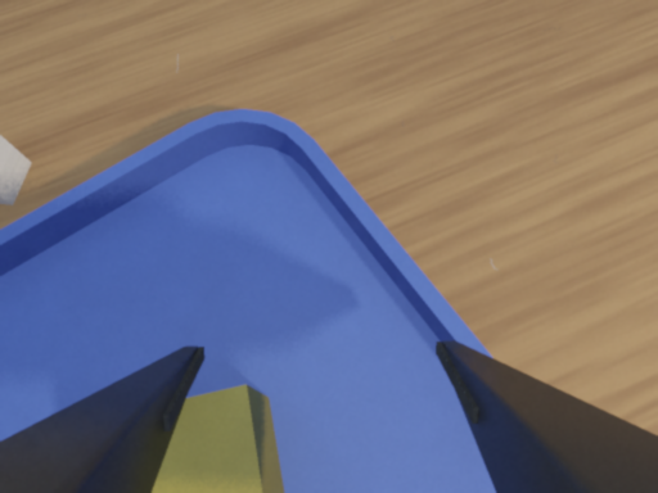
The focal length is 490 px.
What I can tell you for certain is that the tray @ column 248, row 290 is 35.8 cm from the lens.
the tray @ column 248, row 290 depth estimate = 35.8 cm
